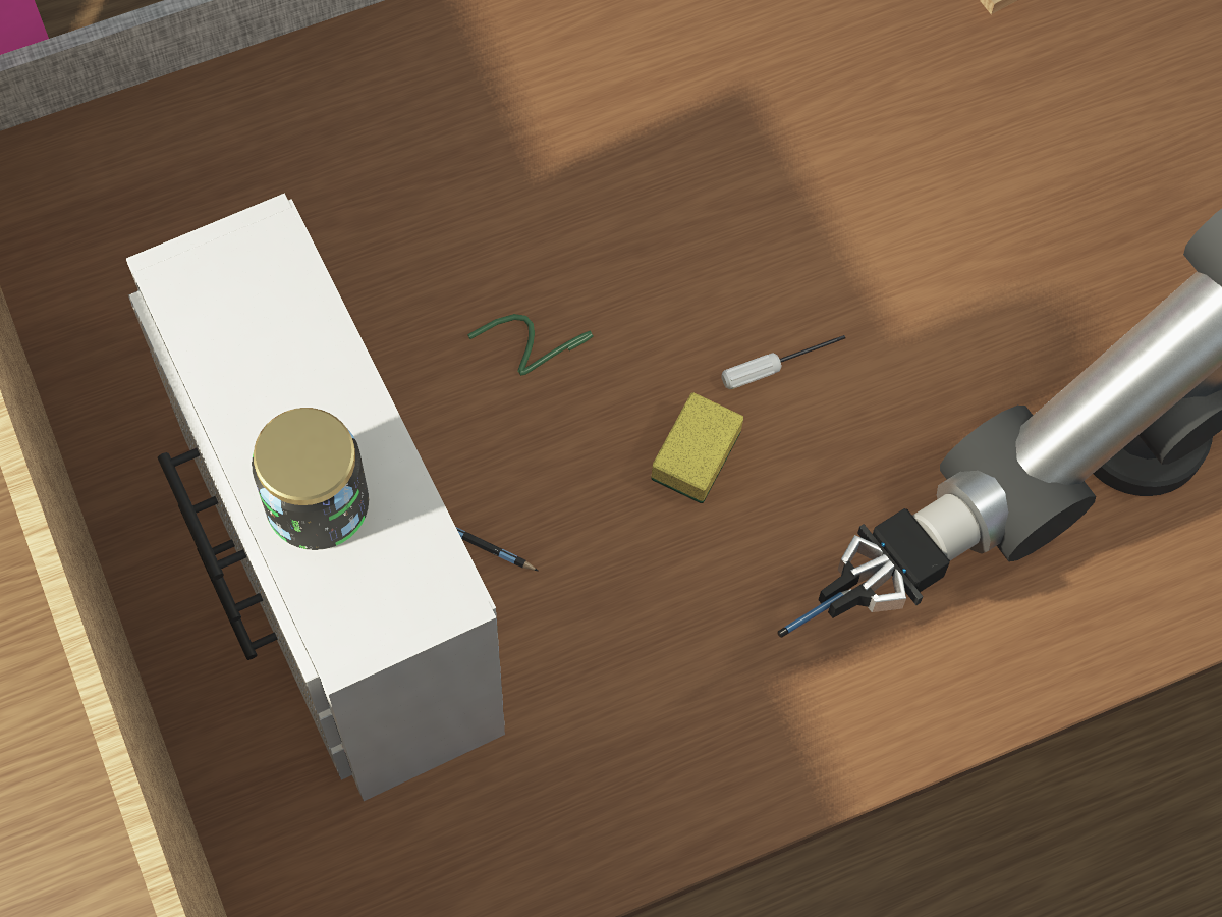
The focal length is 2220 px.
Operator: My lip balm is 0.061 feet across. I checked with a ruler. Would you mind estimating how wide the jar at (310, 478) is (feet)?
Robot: around 0.3 feet
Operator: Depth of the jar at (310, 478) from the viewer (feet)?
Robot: around 5.9 feet
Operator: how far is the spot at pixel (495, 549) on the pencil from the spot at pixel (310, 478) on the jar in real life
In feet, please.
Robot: around 1.7 feet
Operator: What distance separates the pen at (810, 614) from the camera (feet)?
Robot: around 7.1 feet
